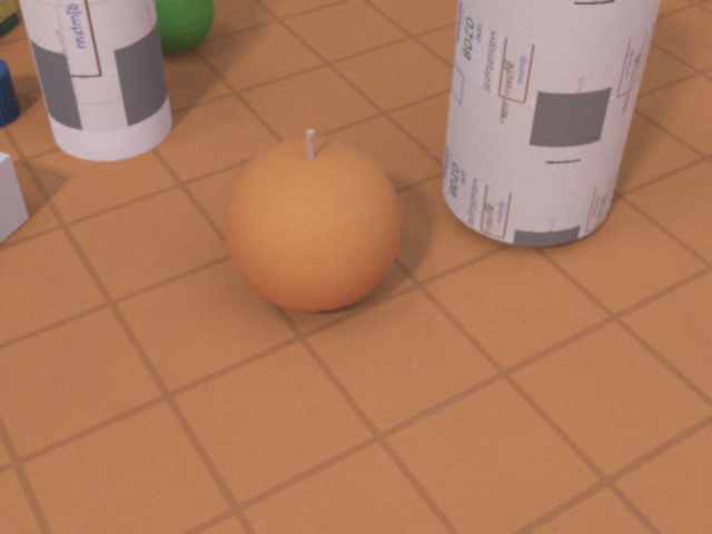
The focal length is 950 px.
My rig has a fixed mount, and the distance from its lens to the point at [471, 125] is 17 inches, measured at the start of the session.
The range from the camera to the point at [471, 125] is 17 inches.
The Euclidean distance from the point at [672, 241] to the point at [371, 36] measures 10 inches.
